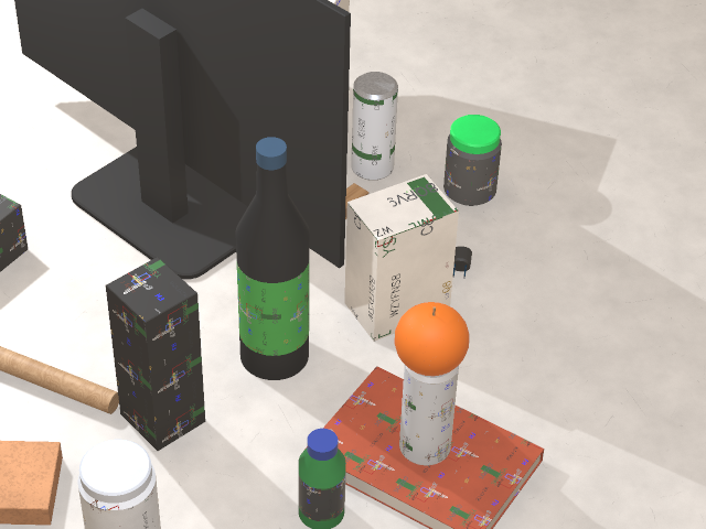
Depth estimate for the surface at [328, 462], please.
About 1.6 m.

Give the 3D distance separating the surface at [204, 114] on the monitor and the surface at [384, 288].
About 0.28 m.

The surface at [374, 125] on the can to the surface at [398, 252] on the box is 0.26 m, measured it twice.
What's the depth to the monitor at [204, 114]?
About 1.85 m.

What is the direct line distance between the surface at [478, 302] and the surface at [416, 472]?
About 0.28 m.

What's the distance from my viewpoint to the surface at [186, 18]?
About 1.78 m.

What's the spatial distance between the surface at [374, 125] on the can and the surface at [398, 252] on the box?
0.26 m.

